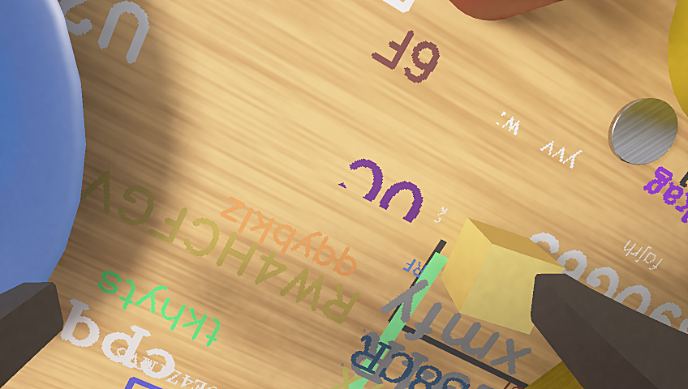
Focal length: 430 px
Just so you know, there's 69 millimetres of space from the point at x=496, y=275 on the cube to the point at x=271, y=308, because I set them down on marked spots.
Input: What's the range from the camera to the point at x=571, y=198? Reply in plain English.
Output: 129 millimetres from the camera.
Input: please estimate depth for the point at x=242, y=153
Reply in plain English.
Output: Depth: 123 millimetres.
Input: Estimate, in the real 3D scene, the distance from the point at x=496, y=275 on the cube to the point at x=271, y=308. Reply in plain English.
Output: I get 69 millimetres.
